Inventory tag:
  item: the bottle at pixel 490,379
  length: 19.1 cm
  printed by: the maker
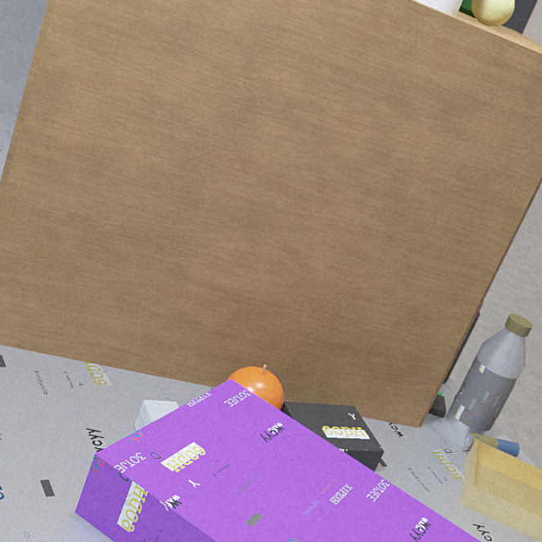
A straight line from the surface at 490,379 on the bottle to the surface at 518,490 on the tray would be 15.1 cm long.
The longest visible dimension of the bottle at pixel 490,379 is 19.1 cm.
